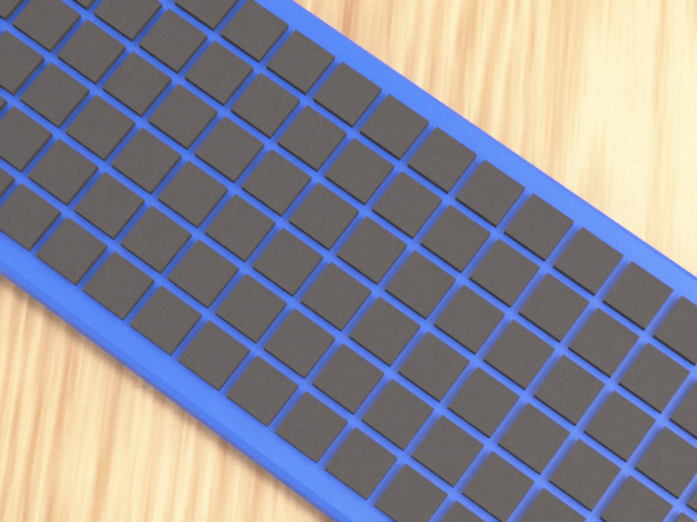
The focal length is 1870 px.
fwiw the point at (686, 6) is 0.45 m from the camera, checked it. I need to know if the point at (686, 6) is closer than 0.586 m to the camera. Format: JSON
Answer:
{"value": true}
